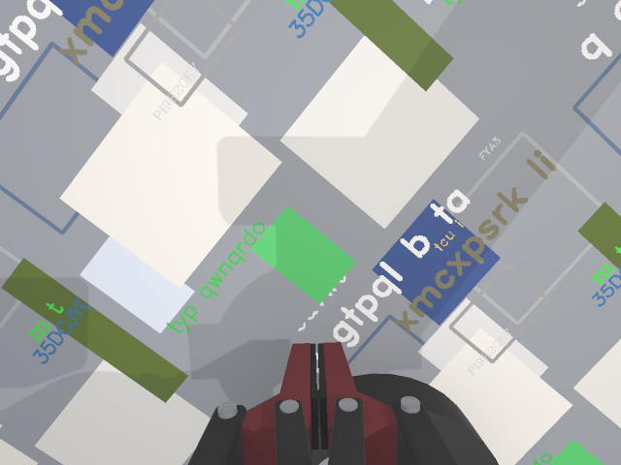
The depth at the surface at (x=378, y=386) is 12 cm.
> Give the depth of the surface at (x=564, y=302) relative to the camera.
12.6 cm
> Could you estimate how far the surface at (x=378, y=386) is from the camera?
12 cm
